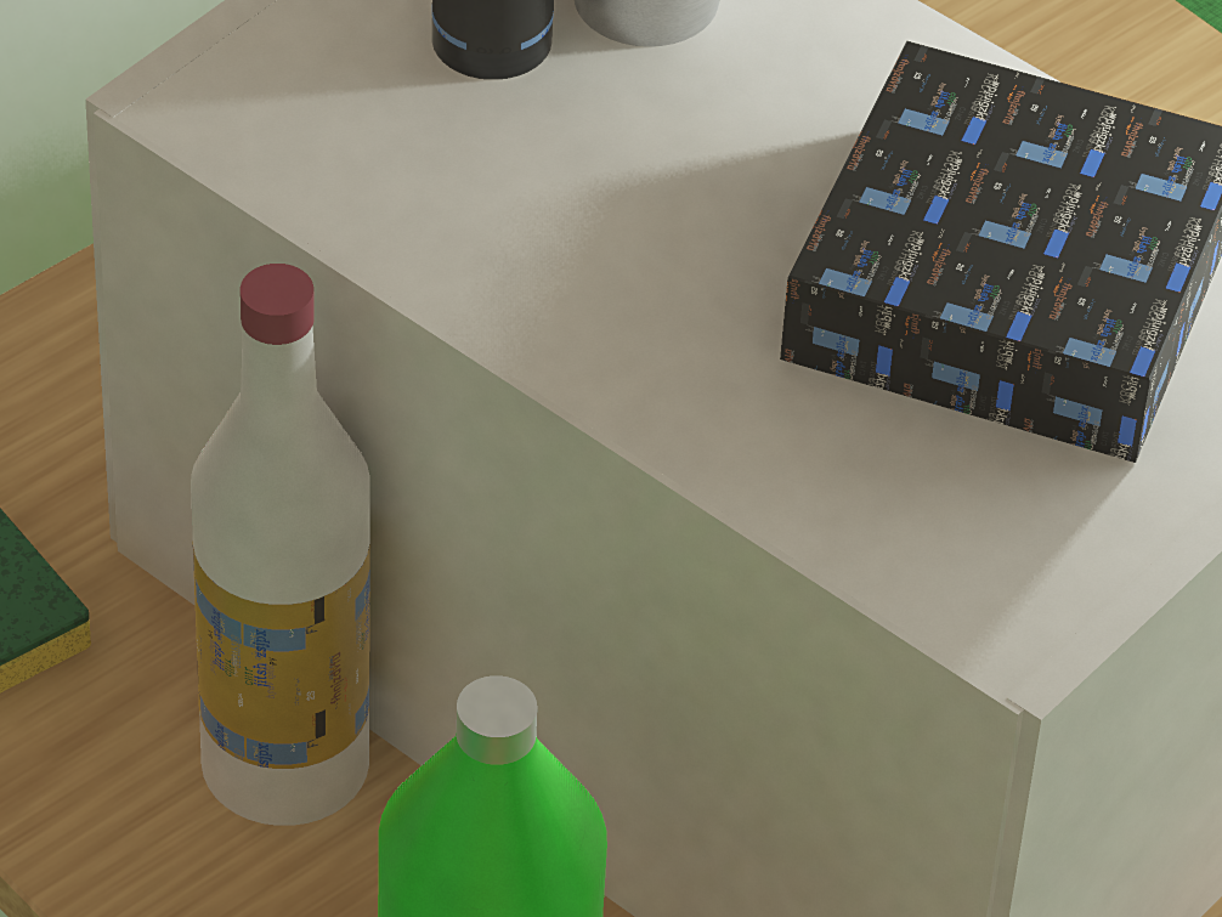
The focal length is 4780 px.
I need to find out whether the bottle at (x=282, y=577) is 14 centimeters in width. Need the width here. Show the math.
Distance from the camera ~ 202.7 cm
Edge pixels: (193, 544), (368, 544)
Apparent size = 368 - 193 = 175 px
True size = distance from the camera * apparent size / focal length = 202.7 * 175 / 4780 = 7.4 cm
